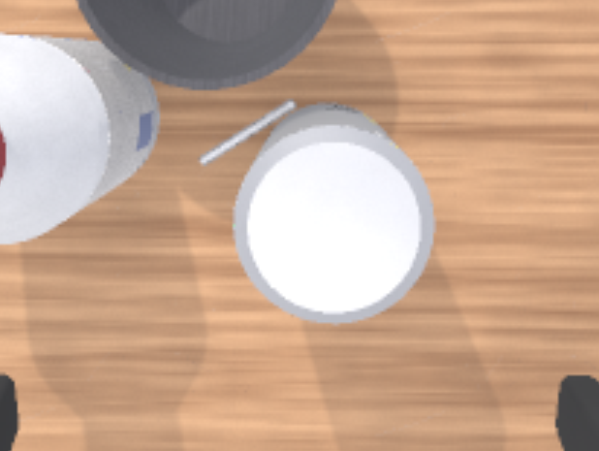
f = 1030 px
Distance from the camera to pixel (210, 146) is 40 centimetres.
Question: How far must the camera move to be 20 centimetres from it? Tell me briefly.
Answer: Going by the figure you gave, it's 20 centimetres.

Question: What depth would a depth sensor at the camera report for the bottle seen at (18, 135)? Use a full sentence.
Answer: The camera depth at the bottle seen at (18, 135) is 25.7 centimetres.

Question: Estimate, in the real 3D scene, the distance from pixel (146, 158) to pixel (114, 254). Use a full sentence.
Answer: The direct distance between pixel (146, 158) and pixel (114, 254) works out to 4.1 centimetres.

